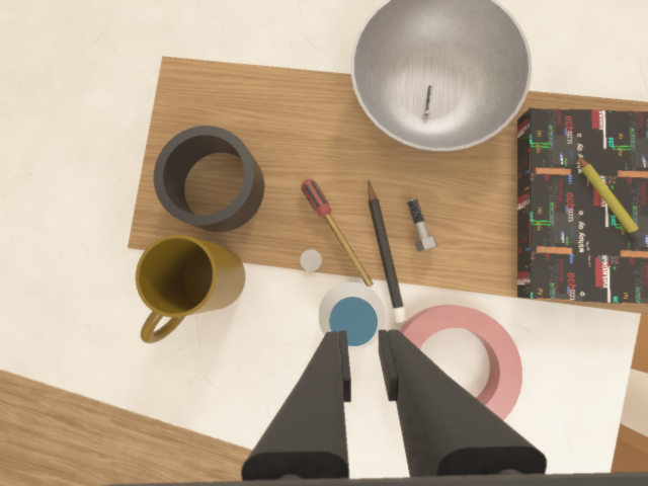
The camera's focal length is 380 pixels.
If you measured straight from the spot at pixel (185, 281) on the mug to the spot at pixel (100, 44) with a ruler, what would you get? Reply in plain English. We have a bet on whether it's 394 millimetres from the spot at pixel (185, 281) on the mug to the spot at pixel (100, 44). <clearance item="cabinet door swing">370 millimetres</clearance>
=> 286 millimetres or so.
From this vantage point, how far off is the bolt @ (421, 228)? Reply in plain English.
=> 367 millimetres, roughly.
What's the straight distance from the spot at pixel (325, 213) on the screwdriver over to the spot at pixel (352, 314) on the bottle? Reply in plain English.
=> That's roughly 158 millimetres.
